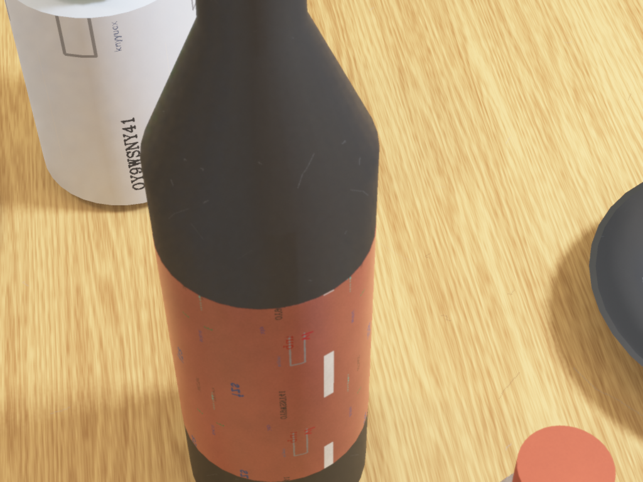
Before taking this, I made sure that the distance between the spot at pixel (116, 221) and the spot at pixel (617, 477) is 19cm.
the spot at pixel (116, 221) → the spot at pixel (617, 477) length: 19cm.
